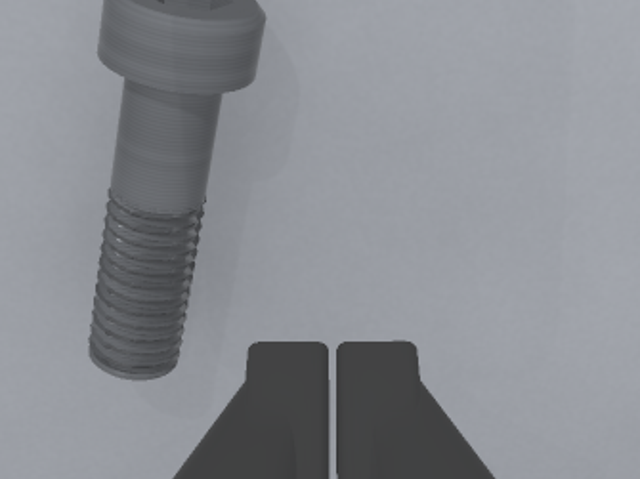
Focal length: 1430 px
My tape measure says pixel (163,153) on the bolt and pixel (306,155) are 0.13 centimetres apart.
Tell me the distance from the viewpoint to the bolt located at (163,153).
Roughly 13.7 centimetres.
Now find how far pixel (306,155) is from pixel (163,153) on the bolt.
0.13 centimetres can't be right. It looks like about 2 centimetres.
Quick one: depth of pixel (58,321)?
Roughly 16.1 centimetres.
